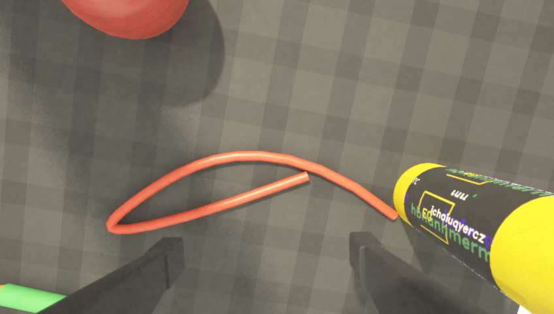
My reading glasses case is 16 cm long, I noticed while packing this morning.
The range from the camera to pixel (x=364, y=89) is 18 cm.
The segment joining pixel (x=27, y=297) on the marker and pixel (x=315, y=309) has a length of 20 cm.
